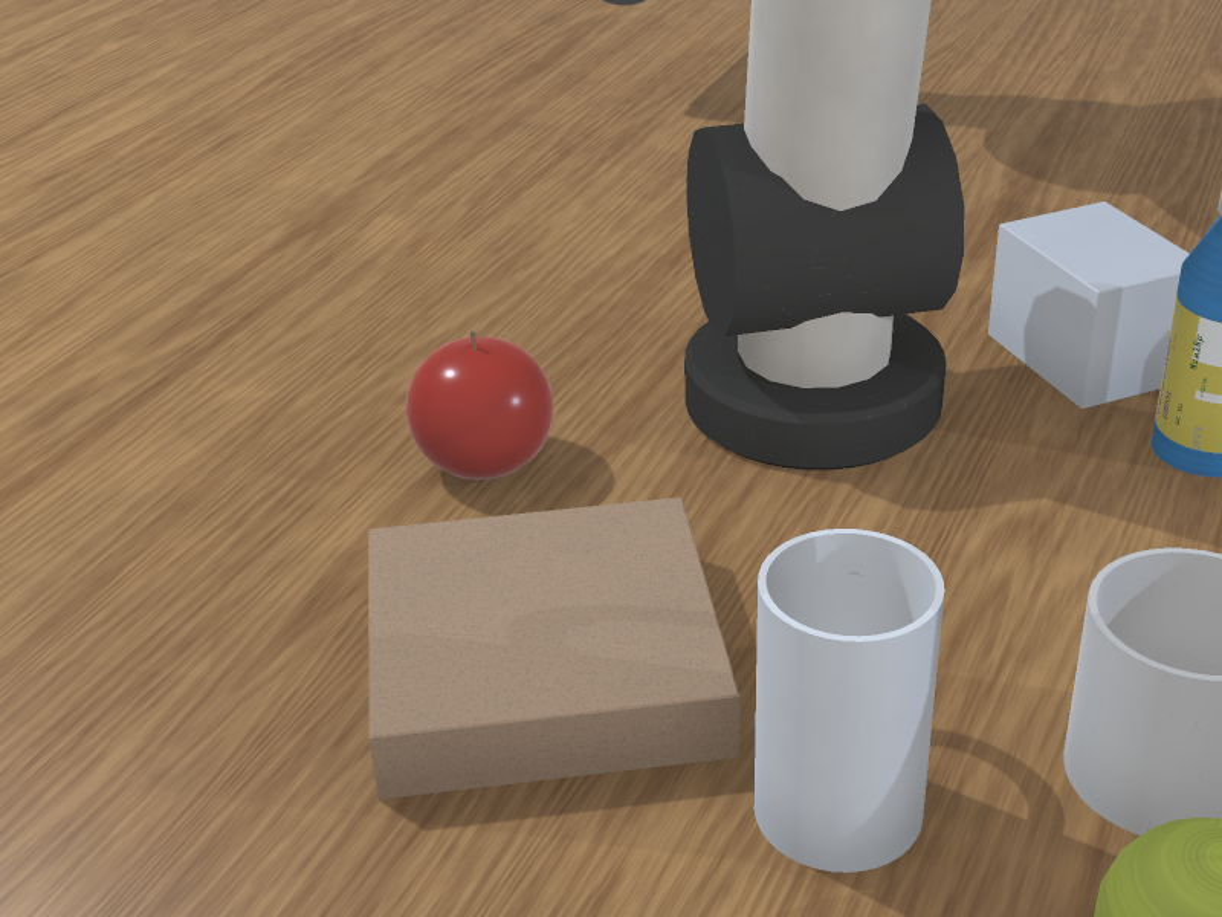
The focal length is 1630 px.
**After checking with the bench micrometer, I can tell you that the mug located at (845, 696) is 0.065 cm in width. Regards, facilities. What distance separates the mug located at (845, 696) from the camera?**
0.582 meters

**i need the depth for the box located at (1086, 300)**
0.878 meters

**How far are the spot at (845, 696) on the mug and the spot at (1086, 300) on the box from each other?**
0.382 meters

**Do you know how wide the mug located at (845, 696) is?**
That 0.065 cm doesn't fit this picture. I'd estimate 0.065 meters.

